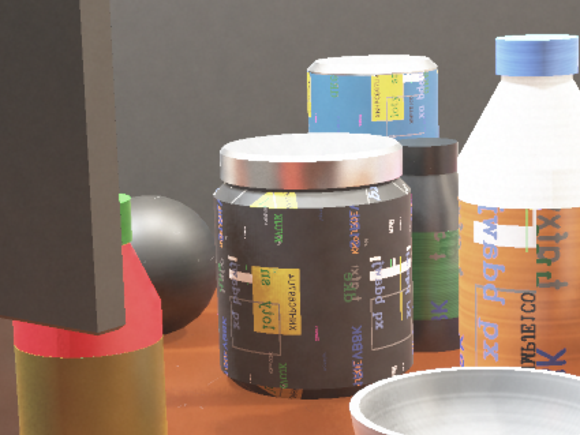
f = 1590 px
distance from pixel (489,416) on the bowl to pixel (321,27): 0.66 m
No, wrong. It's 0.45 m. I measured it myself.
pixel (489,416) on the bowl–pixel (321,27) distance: 0.45 m
